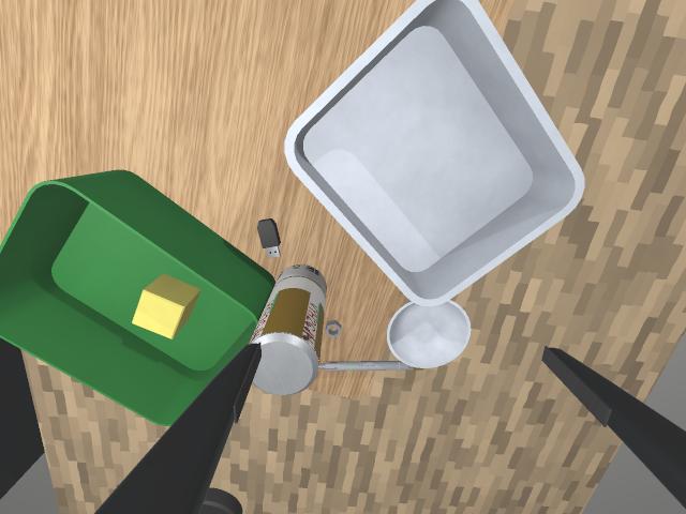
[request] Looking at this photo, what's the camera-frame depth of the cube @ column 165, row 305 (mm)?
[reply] Around 314 millimeters.
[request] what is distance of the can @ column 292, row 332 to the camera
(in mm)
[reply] Around 227 millimeters.
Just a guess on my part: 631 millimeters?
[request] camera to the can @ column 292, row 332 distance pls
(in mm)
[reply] Around 227 millimeters.
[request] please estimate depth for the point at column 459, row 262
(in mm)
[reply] Around 310 millimeters.
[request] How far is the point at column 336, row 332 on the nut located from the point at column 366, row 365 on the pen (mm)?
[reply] Around 53 millimeters.
